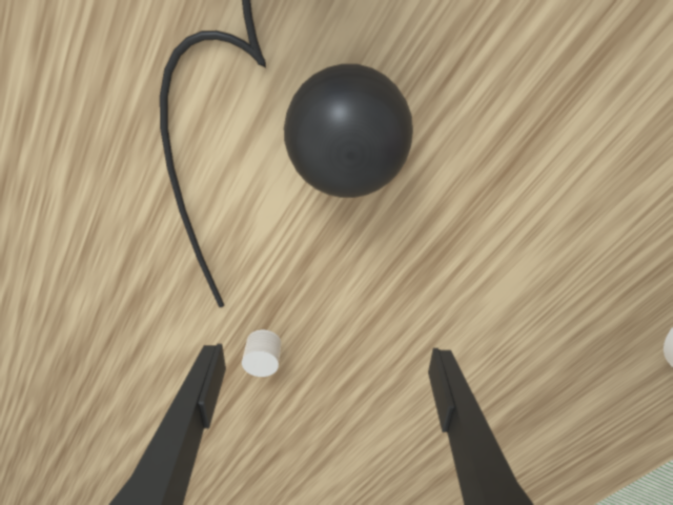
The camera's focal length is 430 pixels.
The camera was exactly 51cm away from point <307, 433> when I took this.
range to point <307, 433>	51cm
